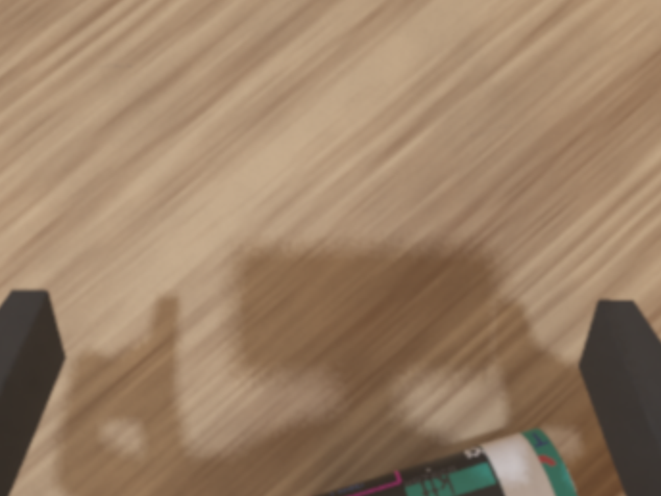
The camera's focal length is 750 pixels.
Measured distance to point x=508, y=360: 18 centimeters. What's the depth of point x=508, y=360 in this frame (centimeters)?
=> 18 centimeters.
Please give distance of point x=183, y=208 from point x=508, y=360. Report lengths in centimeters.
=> ~8.6 centimeters.
